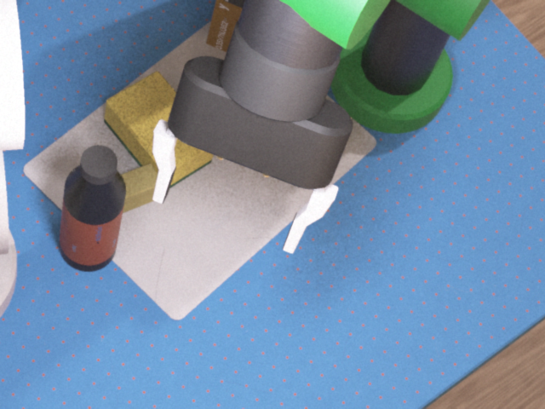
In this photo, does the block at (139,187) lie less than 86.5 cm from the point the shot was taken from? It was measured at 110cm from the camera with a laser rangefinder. no
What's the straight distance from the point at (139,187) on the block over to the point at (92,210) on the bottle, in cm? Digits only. 10.2
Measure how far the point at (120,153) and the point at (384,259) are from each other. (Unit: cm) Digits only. 22.8
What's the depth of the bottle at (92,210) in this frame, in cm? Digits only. 100.2
